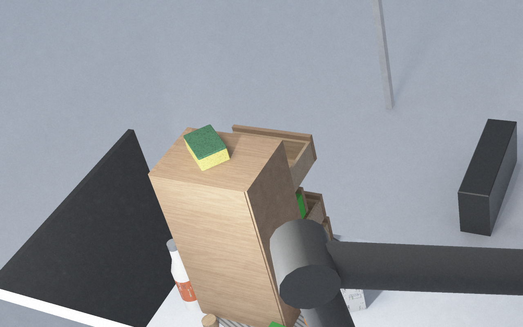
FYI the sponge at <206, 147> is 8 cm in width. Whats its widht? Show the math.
True span = 8.0 cm (given)
So the width is 8.0 cm.
